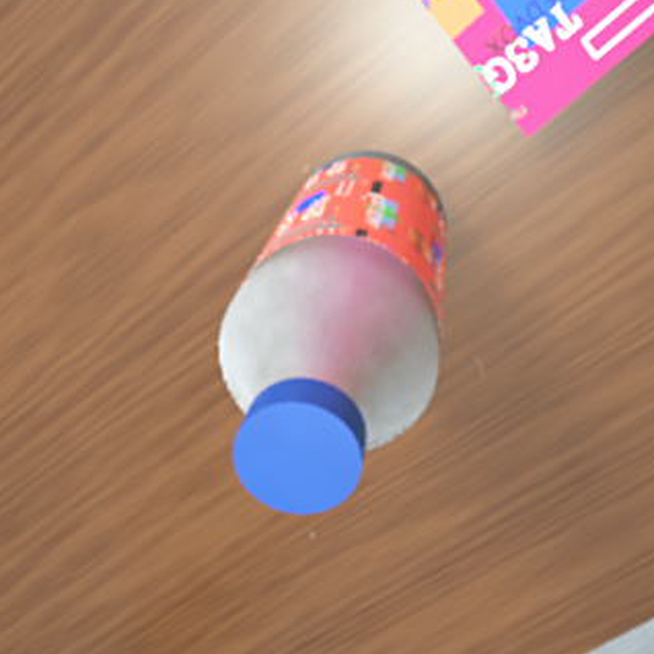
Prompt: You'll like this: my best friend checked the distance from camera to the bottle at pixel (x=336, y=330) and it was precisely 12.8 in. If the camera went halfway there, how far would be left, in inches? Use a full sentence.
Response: That comes to 6.4 in.

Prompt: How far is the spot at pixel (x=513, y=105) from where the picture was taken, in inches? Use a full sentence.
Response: Seen from the camera, the spot at pixel (x=513, y=105) lies at a depth of 18.7 in.

